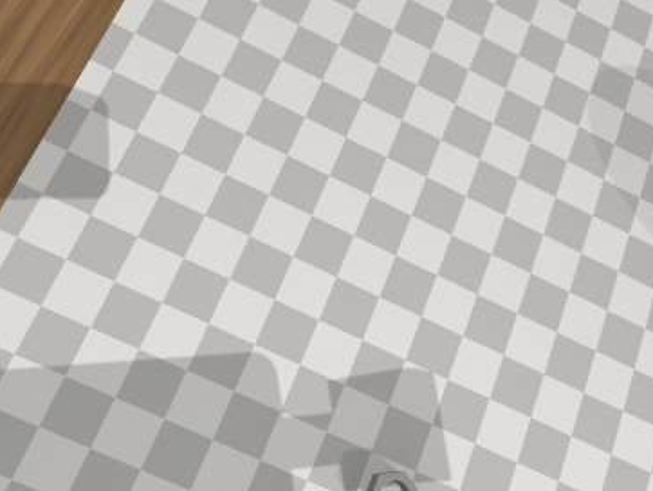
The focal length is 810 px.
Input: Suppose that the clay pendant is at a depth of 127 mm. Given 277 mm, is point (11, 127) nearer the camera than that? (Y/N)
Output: Y
